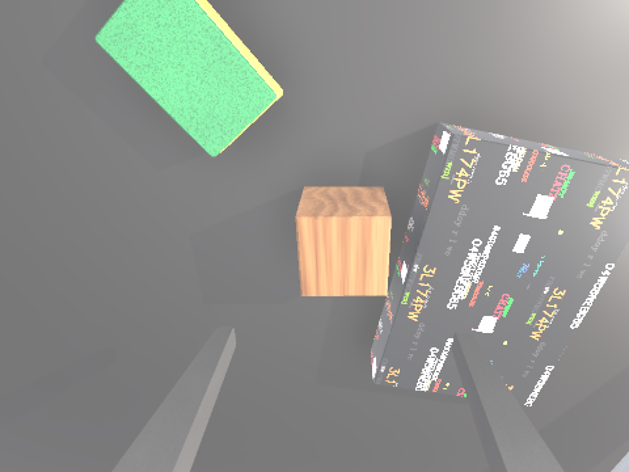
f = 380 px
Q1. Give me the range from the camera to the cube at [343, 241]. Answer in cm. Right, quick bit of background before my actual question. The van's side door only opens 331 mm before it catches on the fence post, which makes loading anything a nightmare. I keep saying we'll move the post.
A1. 24.2 centimeters.

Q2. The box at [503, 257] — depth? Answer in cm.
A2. 25.9 centimeters.

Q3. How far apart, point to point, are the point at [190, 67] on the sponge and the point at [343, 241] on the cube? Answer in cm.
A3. 13.8 centimeters.

